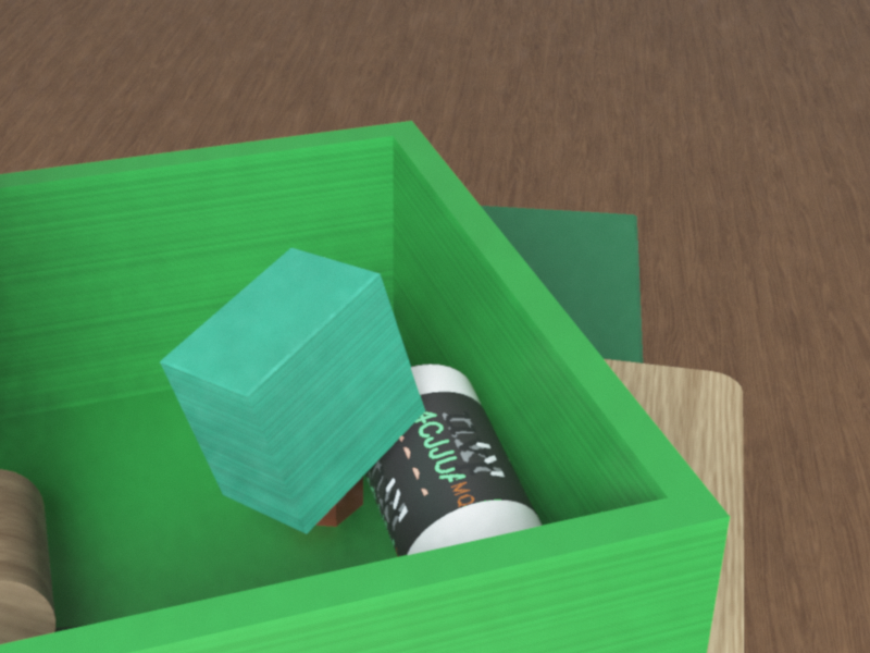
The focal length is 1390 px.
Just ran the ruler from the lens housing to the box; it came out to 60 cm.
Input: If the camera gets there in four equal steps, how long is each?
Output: It works out to 15 cm.
